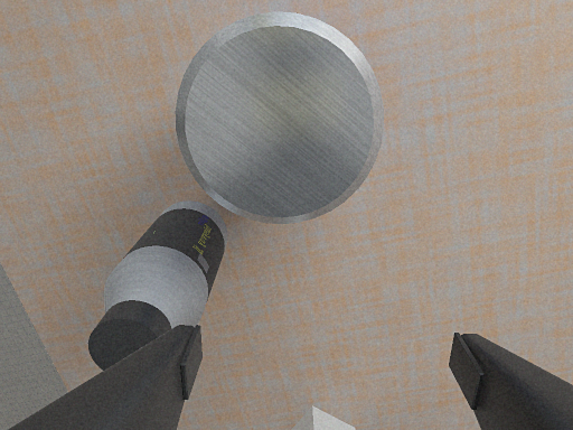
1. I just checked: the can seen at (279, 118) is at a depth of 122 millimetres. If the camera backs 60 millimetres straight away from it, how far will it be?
It works out to 182 millimetres.
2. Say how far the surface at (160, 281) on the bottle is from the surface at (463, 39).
I get 207 millimetres.
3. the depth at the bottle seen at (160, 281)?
That's 178 millimetres.
